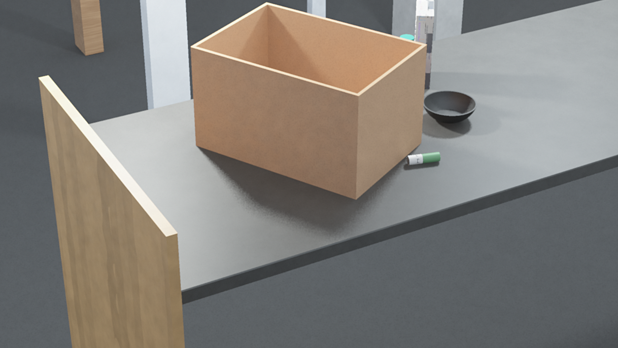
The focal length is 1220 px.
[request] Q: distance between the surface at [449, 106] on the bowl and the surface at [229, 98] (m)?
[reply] around 0.52 m
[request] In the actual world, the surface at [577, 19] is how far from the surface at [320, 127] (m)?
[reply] around 1.03 m
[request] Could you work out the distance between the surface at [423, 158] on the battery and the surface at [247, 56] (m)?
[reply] around 0.43 m
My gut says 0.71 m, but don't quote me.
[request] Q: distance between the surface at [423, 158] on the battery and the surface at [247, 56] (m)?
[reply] around 0.43 m
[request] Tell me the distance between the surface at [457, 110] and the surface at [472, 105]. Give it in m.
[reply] around 0.04 m
